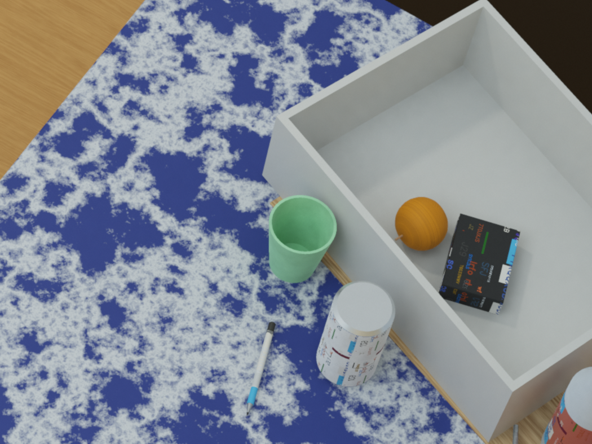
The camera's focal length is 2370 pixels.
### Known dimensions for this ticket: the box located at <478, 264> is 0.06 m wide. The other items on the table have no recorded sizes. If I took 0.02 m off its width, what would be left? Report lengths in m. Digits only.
0.04

